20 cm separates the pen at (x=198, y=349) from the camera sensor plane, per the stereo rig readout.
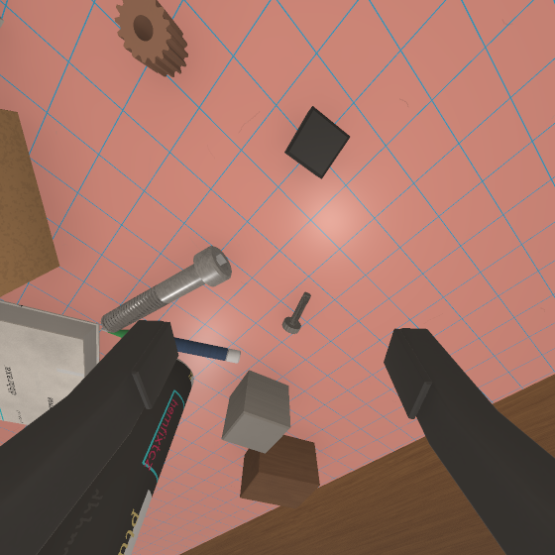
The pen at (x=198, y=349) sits 20 cm from the camera.
